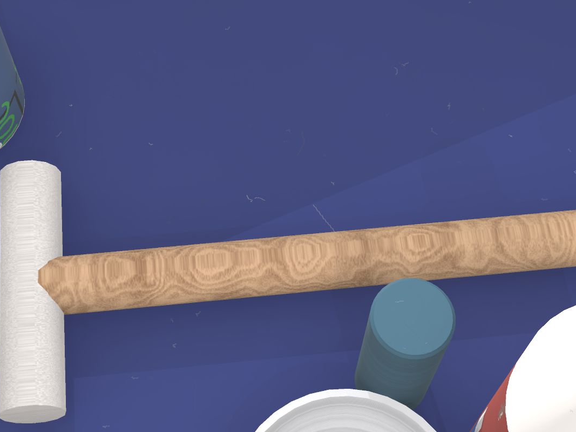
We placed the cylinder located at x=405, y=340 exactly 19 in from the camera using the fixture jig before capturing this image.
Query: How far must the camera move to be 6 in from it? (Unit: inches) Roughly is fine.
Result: 13 in
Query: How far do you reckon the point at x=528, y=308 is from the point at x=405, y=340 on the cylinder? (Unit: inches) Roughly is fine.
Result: approx. 5 in
